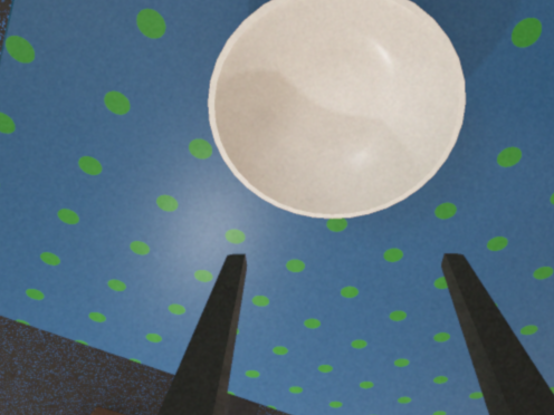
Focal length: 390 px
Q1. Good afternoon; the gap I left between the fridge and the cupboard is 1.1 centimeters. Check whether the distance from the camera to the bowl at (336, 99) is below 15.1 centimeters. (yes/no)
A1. No

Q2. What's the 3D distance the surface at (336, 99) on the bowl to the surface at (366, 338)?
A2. About 25.9 centimeters, straight-line.

